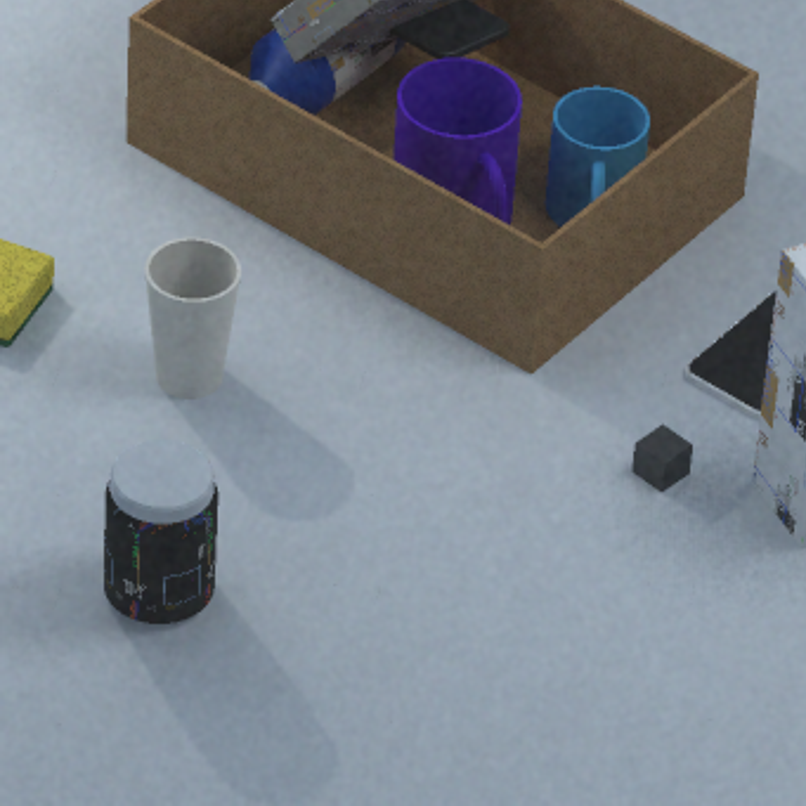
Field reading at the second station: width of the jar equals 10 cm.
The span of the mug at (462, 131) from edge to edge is 12 cm.
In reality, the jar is 10 cm wide.
